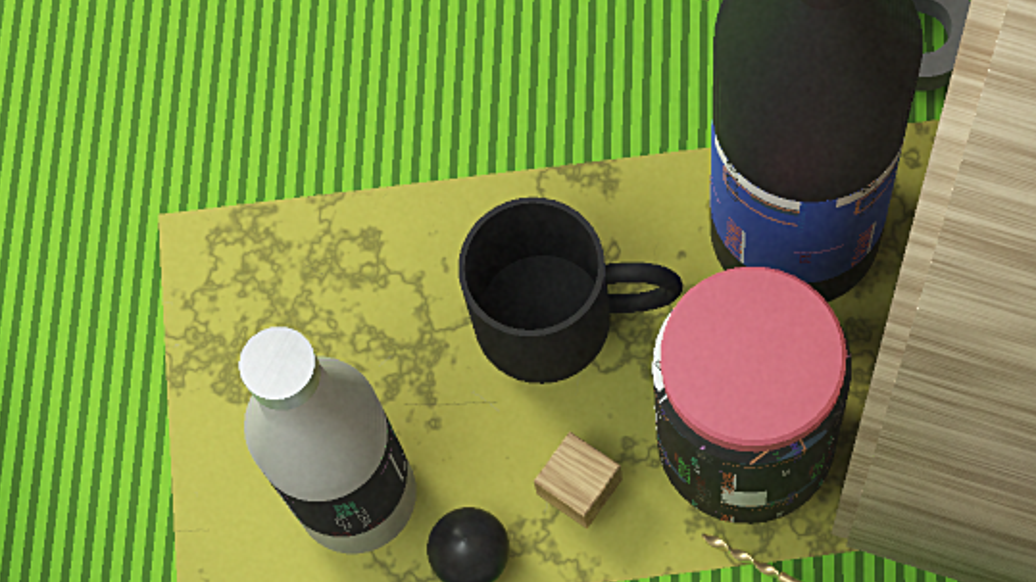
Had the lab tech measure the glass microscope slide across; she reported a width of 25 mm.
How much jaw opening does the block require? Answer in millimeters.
32
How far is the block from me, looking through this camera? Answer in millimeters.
1114
